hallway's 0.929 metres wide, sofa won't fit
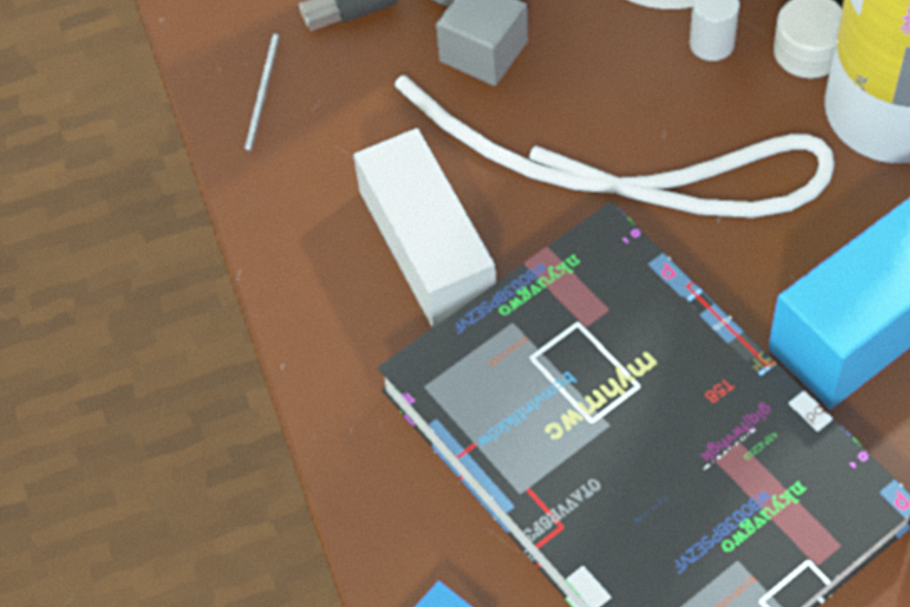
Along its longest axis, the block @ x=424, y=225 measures 0.076 metres.
